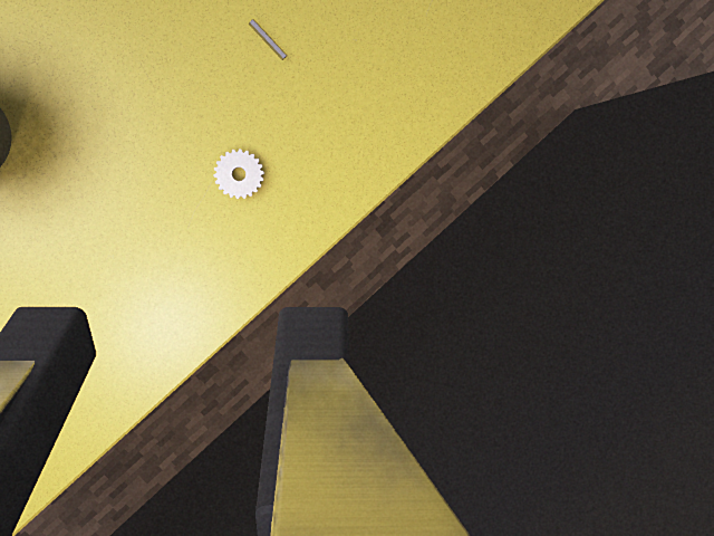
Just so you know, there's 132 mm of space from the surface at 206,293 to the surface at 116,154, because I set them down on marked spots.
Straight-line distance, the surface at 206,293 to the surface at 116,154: 132 mm.
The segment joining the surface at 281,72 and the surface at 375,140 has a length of 95 mm.
